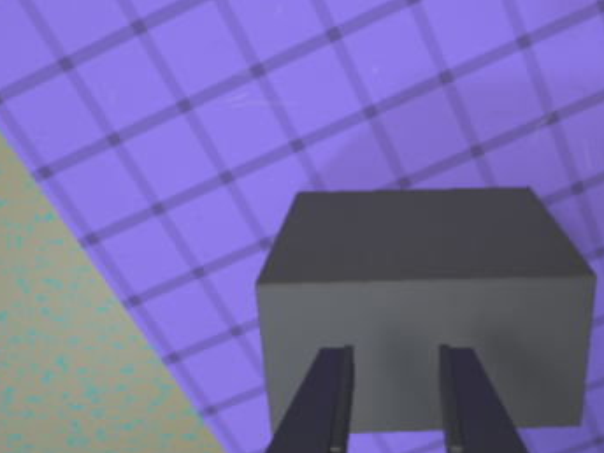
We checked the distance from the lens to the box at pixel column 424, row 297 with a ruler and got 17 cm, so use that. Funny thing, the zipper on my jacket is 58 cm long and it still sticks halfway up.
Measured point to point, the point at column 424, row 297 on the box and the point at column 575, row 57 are 12.6 cm apart.
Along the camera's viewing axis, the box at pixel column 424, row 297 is 17 cm out.
